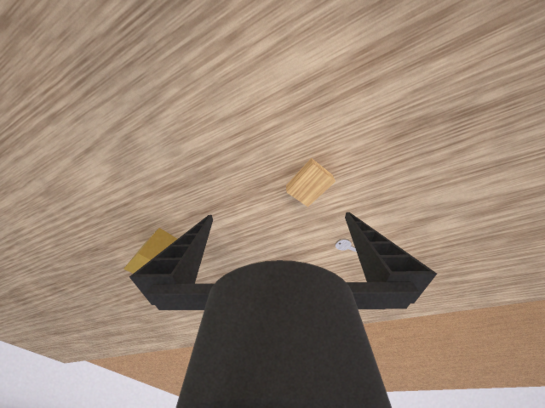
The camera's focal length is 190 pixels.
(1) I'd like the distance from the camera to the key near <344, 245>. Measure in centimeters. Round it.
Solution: 30
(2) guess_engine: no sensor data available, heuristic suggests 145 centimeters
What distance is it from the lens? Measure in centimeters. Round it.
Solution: 30
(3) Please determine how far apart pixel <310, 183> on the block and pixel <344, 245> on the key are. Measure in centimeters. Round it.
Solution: 14
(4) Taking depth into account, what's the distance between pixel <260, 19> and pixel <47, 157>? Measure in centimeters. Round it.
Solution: 31
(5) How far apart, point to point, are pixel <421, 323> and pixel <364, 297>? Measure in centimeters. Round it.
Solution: 247
